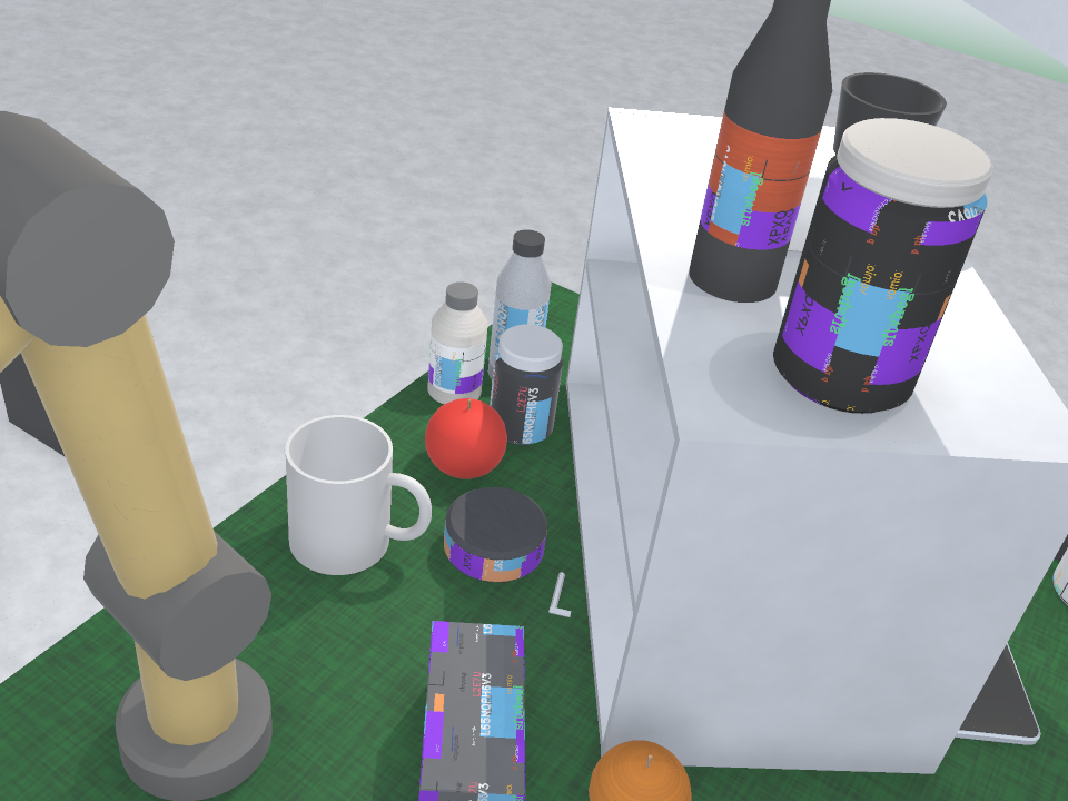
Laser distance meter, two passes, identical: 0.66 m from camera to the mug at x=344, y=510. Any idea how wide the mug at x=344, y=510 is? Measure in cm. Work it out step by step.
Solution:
Depth = 66.0 cm (your figure)
Edge pixels: (287, 497), (425, 491)
Apparent size = sqrt((425 - 287)^2 + (497 - 491)^2) = 138 px
Focal length: about 1110 px
Real size = depth * apparent size / focal length = 66.0 * 138 / 1110 = 8.2 cm
